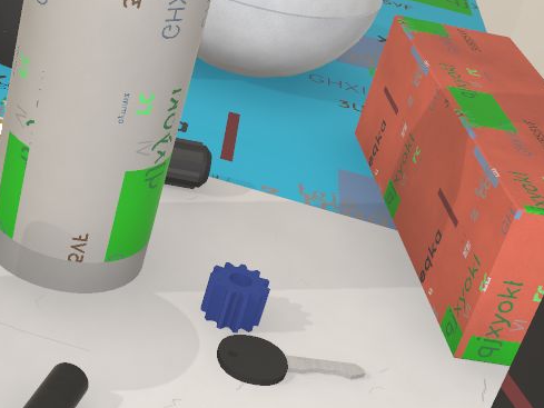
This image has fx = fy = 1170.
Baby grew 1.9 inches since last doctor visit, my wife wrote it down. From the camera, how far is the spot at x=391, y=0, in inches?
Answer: around 36.4 inches
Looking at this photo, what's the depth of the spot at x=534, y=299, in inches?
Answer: around 19.2 inches
